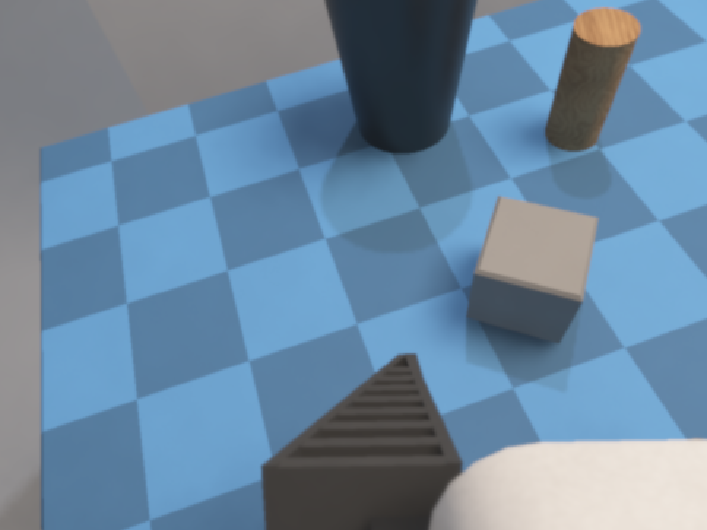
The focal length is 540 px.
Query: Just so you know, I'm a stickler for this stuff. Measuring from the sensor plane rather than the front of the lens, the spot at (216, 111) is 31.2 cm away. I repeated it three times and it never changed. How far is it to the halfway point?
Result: 15.6 cm
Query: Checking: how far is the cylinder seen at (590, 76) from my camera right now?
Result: 23.2 cm
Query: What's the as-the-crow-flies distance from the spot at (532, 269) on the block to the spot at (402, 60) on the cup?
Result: 10.2 cm
